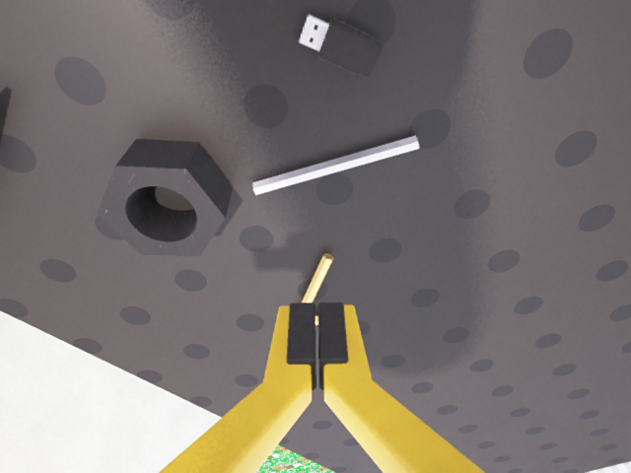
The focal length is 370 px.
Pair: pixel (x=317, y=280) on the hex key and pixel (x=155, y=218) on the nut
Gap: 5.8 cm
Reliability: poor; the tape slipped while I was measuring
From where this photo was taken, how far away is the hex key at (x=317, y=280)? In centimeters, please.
approx. 17.9 cm
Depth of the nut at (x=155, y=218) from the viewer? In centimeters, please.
approx. 14.6 cm
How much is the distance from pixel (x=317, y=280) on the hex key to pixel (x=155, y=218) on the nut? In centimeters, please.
approx. 7.7 cm
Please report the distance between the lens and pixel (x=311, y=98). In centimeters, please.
approx. 12.8 cm
